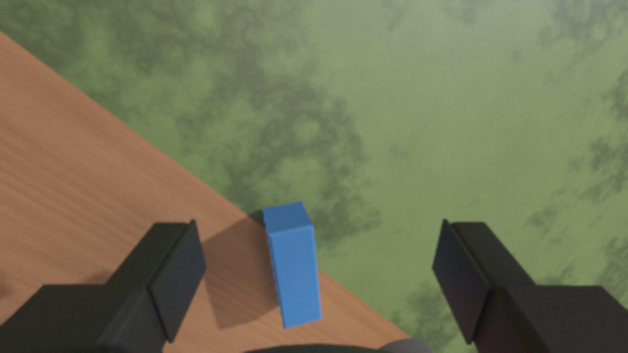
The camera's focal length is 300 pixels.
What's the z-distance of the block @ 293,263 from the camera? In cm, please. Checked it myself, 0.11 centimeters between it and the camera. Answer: I think there's been a mix-up: it looks like 17.8 centimeters, not 0.11 centimeters.
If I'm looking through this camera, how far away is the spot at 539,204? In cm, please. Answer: 26.6 centimeters.
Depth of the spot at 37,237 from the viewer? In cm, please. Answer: 16.8 centimeters.
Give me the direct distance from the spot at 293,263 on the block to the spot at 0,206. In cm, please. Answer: 15.9 centimeters.
